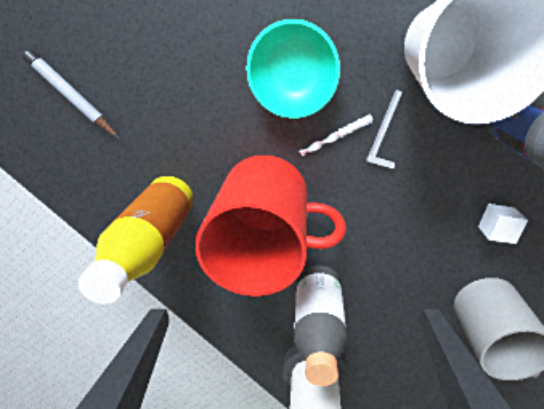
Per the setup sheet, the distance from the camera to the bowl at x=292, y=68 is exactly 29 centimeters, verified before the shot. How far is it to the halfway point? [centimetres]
14.5
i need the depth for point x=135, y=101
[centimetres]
32.1
